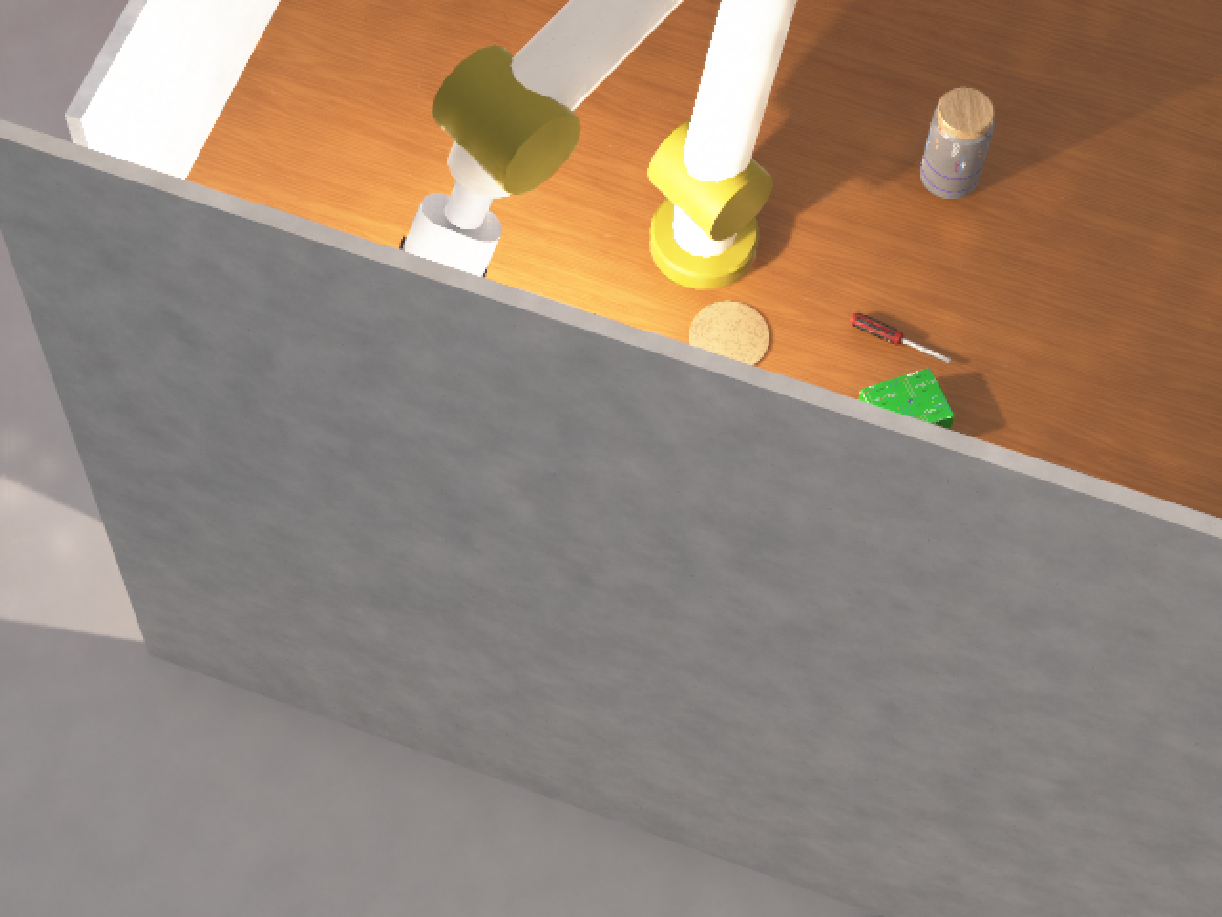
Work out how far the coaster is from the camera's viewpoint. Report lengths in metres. 3.08 meters
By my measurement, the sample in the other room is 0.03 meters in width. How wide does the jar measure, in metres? 0.07 meters
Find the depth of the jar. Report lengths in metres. 3.07 meters
